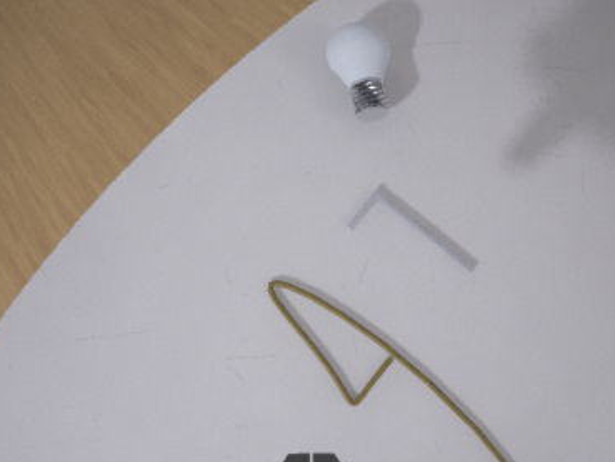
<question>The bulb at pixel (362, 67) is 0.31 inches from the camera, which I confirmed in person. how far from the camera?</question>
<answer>About 8 inches, going by the photo. Is 0.31 inches a typo?</answer>
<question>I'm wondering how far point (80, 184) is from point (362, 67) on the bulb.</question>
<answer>Somewhere around 37 inches.</answer>
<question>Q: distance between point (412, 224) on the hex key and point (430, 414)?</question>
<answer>4 inches</answer>
